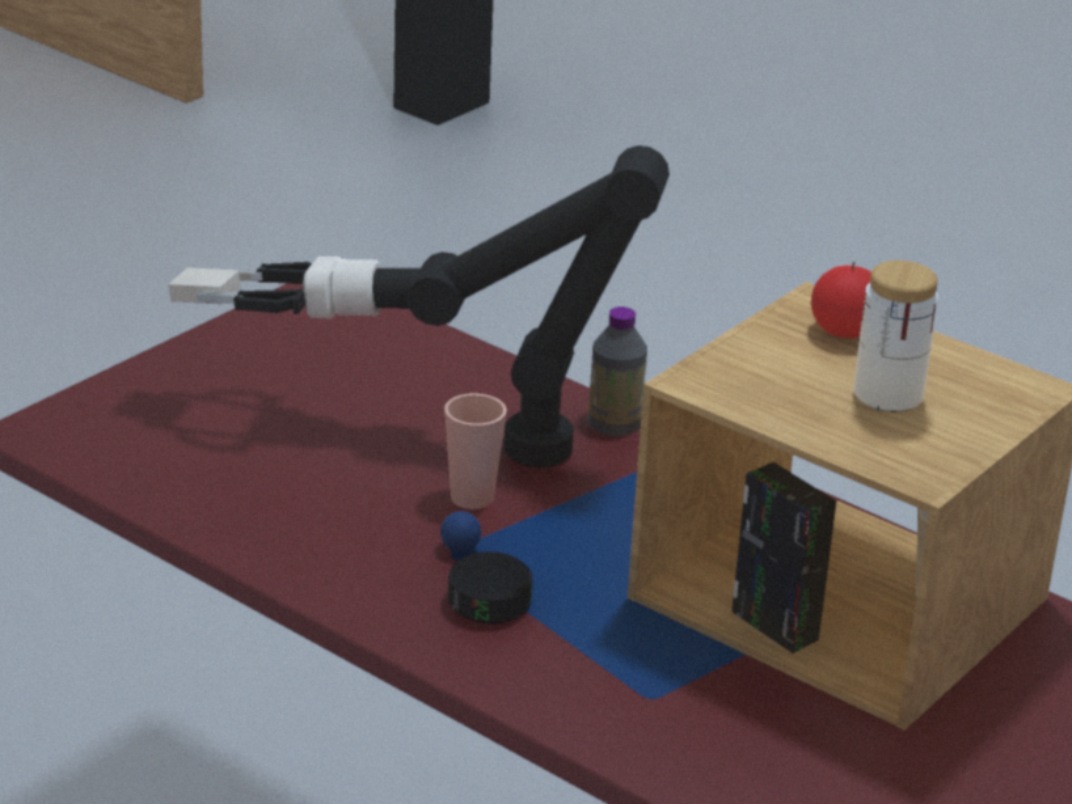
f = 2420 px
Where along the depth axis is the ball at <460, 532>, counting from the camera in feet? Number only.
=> 8.2
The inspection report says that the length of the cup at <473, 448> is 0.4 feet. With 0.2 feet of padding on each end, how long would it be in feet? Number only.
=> 0.8
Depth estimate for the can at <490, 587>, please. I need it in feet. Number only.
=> 7.9
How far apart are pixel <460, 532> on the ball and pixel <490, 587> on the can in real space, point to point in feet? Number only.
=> 0.3
